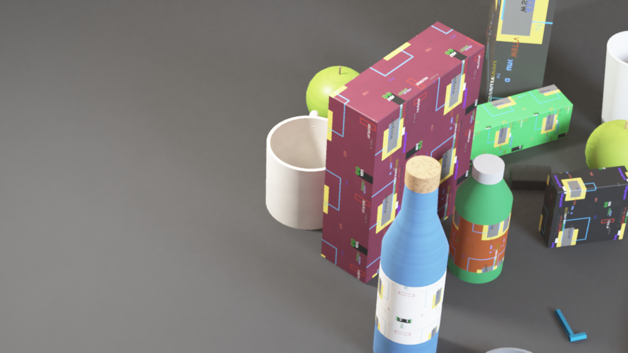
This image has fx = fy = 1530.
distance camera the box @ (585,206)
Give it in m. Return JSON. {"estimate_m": 1.54}
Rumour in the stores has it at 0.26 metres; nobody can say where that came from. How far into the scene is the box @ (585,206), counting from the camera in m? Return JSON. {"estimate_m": 1.54}
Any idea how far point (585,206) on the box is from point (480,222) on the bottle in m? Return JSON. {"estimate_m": 0.13}
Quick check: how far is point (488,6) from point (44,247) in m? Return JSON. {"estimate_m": 0.66}
